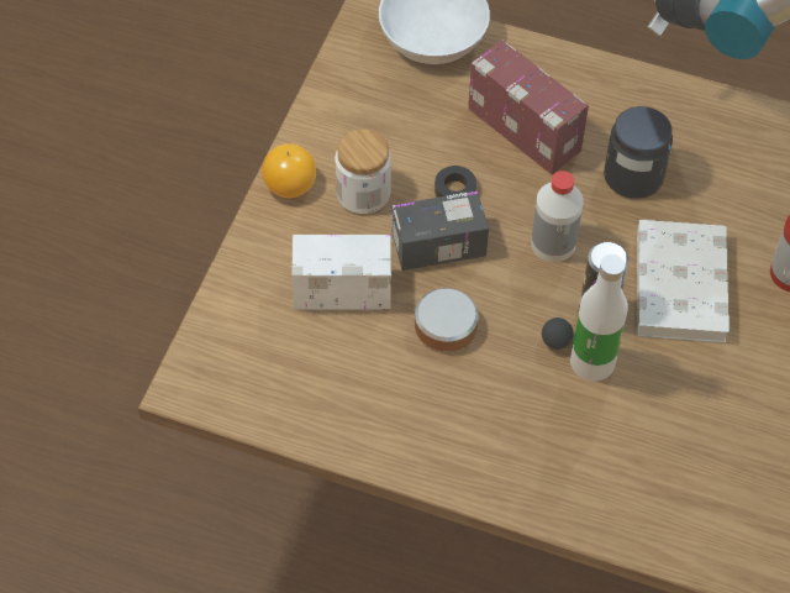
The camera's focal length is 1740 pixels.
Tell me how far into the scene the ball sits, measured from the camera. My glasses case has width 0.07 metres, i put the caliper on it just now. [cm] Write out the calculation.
Physical span ≈ 4.1 cm
Edges: (542, 333), (573, 333)
Span in the image = 573 - 542 = 31 px
Distance = focal length · physical span / span in the image = 1740 · 4.1 / 31 = 230.1 cm
